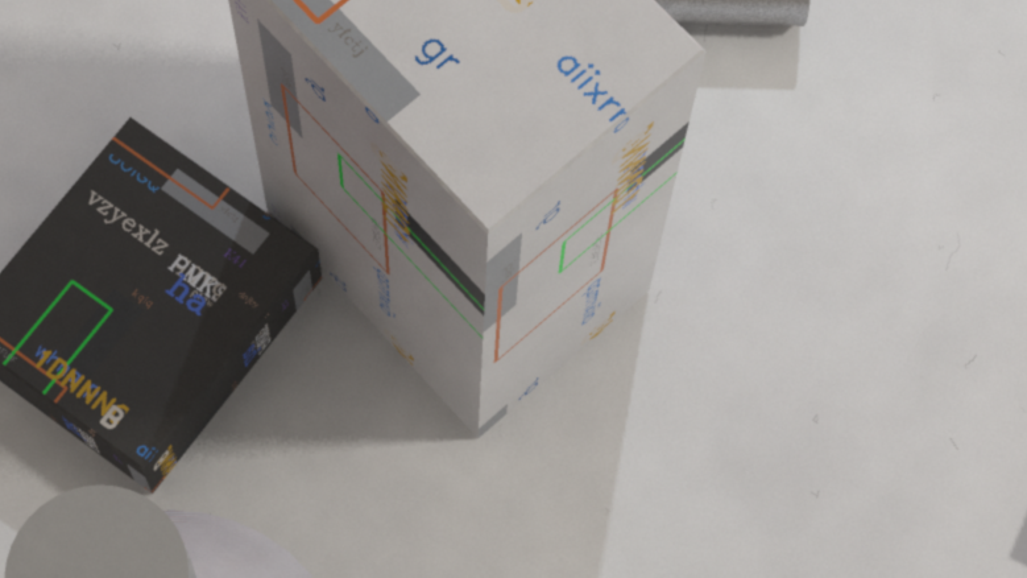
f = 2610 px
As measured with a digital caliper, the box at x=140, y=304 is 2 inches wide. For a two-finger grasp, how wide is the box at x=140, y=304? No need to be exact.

2 inches

